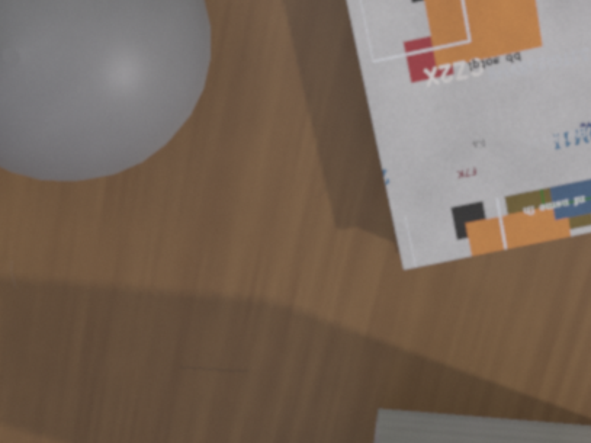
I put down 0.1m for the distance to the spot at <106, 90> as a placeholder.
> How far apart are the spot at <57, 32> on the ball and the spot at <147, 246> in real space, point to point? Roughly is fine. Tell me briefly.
0.09m or so.
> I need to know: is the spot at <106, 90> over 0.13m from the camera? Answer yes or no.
Yes
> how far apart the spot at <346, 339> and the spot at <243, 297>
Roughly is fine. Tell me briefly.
My estimate is 0.03m.
